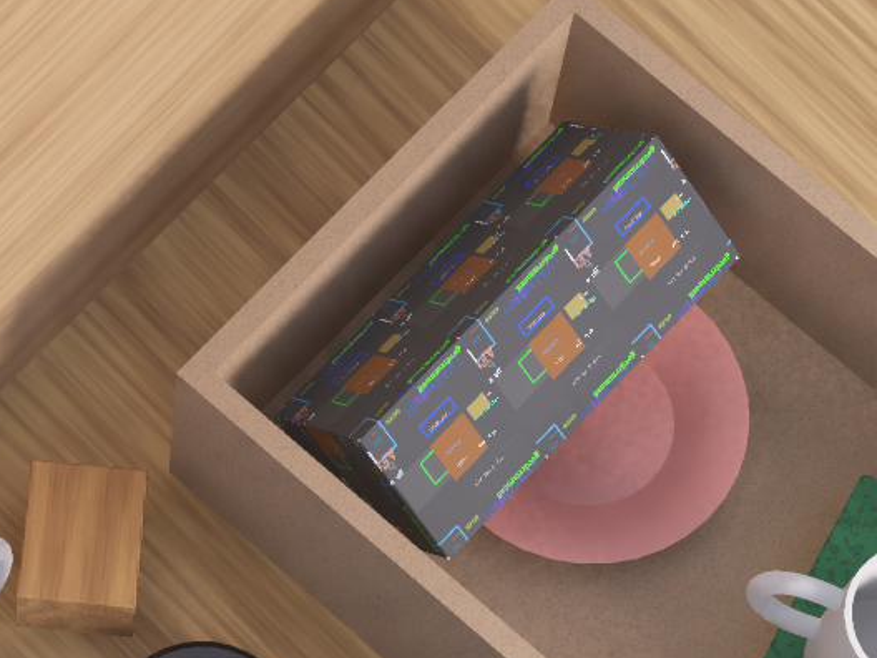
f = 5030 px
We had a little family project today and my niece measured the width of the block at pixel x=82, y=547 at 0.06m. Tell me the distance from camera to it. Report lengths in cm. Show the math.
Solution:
Actual size ≈ 6.0 cm (your figure)
Edge pixels: (22, 542), (141, 554)
Size in pixels = √((141 − 22)² + (554 − 542)²) = 120 px
Distance from the camera = focal length × actual size / size in pixels = 5030 × 6.0 / 120 = 251.5 cm
